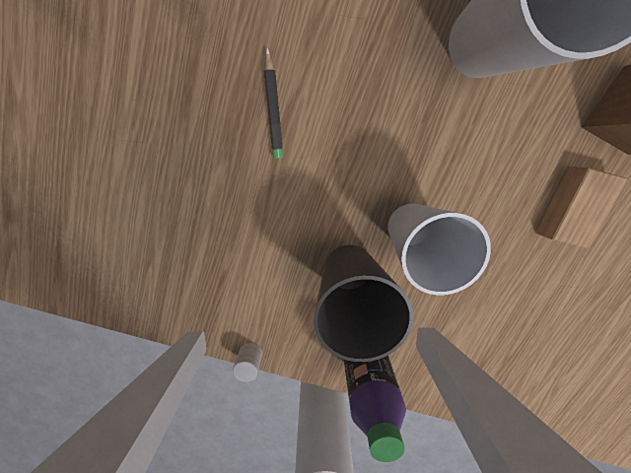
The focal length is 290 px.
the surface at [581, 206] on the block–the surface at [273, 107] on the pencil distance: 31 centimeters.
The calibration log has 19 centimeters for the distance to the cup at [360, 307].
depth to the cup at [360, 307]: 19 centimeters.
